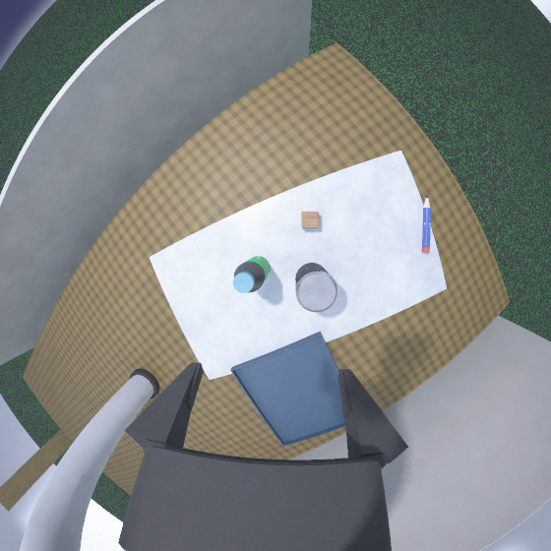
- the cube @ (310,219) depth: 0.45 m
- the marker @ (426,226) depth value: 0.45 m
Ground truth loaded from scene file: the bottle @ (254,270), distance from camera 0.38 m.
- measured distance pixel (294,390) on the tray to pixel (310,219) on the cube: 0.38 m
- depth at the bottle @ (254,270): 0.38 m
